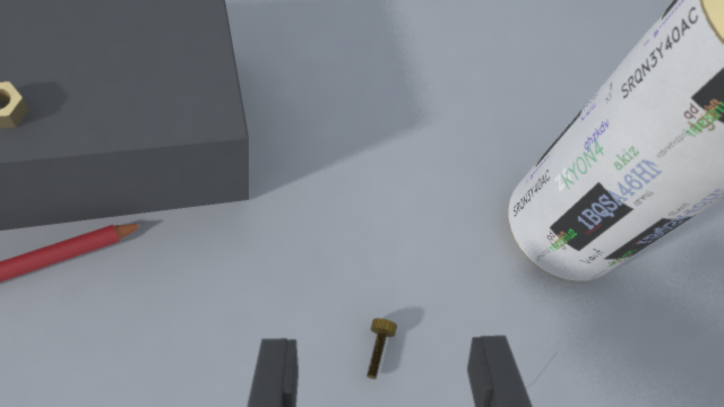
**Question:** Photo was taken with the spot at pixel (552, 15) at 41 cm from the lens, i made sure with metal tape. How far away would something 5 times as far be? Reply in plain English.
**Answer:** That would be 205 cm.

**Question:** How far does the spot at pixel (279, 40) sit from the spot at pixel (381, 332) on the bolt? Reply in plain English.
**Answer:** I get 19 cm.

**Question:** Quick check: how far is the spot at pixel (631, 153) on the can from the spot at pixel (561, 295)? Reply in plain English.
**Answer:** Straight line: 11 cm.

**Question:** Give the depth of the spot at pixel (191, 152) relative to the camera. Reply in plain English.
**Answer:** The depth is 26 cm.

